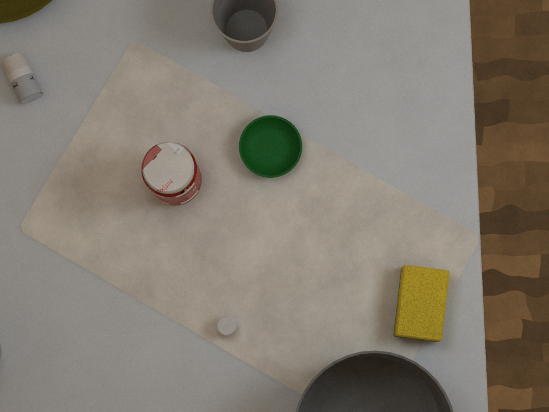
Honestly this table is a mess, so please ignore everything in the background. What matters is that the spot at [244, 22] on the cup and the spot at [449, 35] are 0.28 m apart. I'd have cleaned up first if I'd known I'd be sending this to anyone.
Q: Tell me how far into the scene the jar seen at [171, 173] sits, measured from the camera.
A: 1.61 m
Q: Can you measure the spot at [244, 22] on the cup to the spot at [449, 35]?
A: 0.28 m
